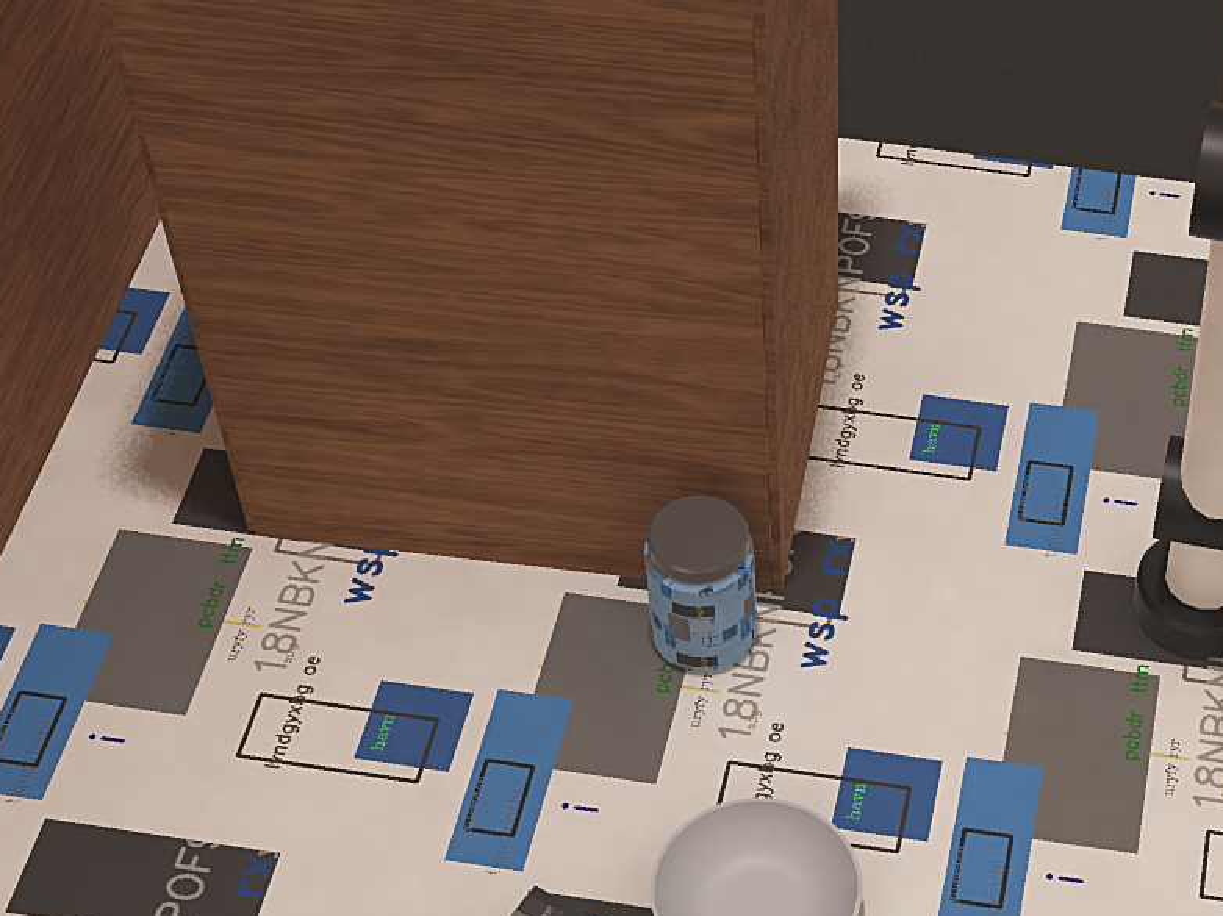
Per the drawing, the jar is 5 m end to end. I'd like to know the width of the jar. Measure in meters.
Around 0.07 m, I'd say.
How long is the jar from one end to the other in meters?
About 0.13 m, going by the photo. Is 5 m a typo?
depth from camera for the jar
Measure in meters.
I'd estimate 1.83 m.
